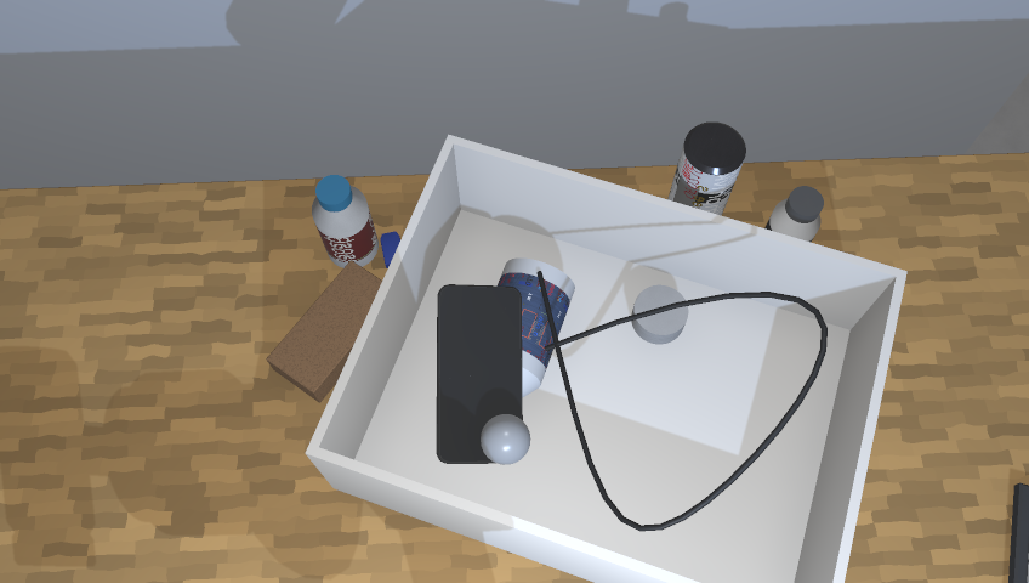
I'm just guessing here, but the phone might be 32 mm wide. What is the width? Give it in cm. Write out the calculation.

Depth: about 78.0 cm
Edge pixels: (437, 373), (521, 374)
Size in the image = sqrt((521 - 437)^2 + (374 - 373)^2) = 84 px
Focal length: about 950 px
Physical size = depth * size in the image / focal length = 78.0 * 84 / 950 = 6.9 cm
